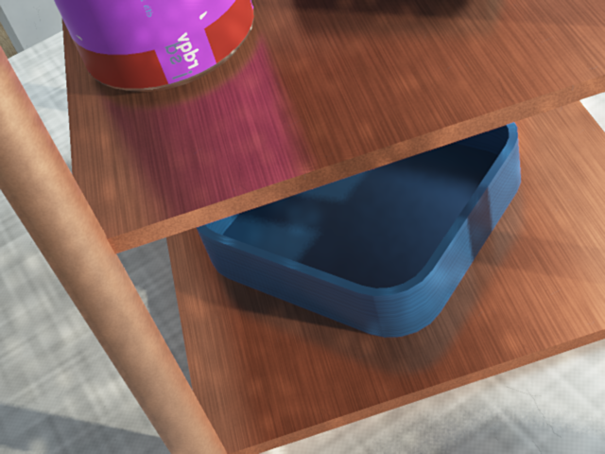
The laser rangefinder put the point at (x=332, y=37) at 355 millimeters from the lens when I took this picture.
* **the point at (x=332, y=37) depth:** 355 millimeters
